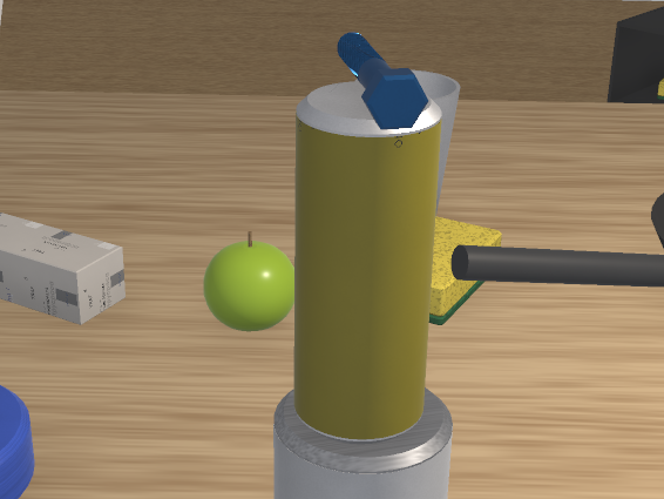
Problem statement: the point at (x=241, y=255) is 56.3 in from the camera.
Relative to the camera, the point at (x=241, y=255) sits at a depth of 56.3 in.
